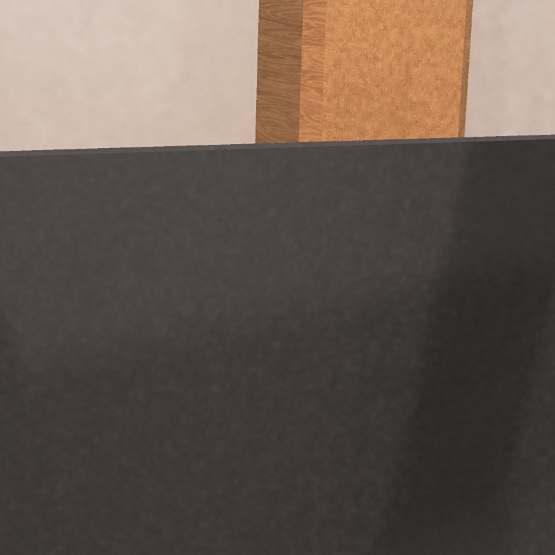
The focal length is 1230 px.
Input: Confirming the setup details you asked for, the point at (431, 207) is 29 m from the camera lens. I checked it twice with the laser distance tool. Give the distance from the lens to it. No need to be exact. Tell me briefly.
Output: That 29 m doesn't fit this picture. I'd estimate 29 inches.
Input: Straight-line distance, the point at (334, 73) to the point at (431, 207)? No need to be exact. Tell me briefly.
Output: Estimated: 54 inches.
